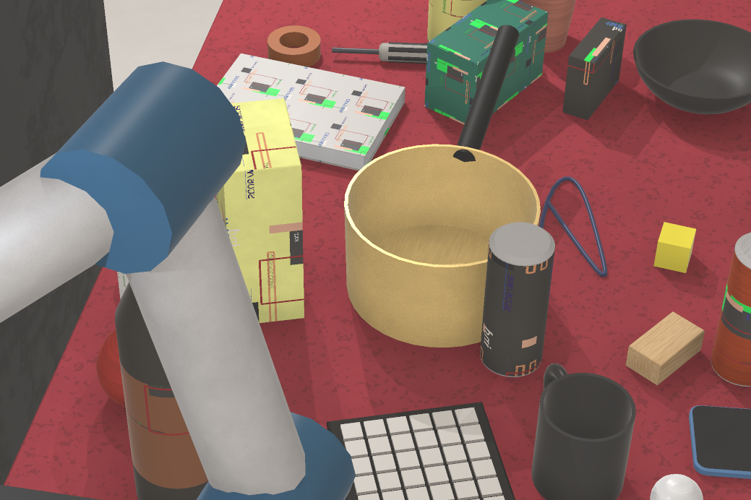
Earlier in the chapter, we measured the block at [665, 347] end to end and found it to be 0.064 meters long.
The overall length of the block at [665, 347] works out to 0.064 meters.
